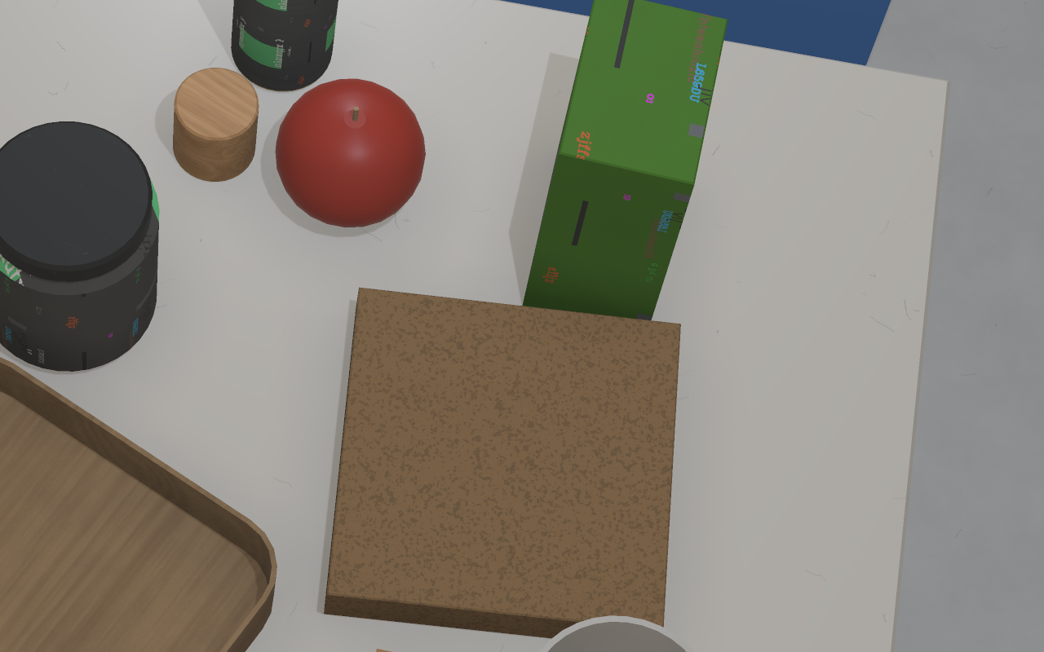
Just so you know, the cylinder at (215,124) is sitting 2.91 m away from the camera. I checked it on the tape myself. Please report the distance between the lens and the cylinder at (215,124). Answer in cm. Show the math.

Distance ≈ 291.0 cm (from the question)
No estimate is needed, so the answer is 291.0 cm.
